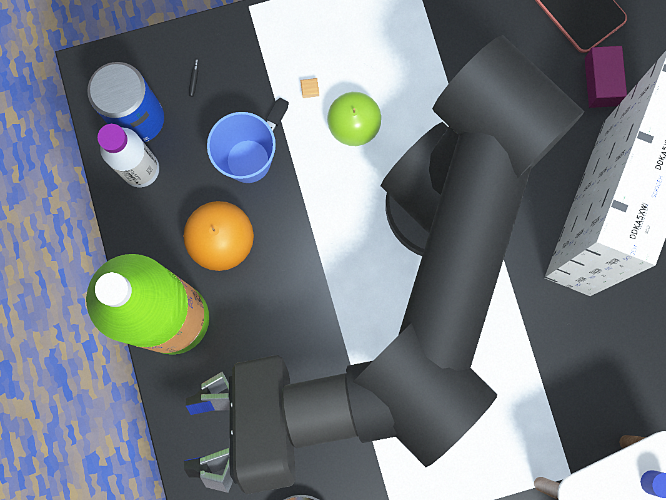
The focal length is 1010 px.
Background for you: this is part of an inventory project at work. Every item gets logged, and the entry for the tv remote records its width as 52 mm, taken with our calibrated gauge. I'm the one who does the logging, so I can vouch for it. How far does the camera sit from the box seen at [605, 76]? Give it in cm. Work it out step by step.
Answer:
True span ≈ 4.5 cm
Edge pixels: (586, 78), (624, 74)
Span in pixels = √((624 - 586)² + (78 - 74)²) = 38 px
Distance from the camera = focal length × true span / span in pixels = 1010 × 4.5 / 38 = 119.6 cm
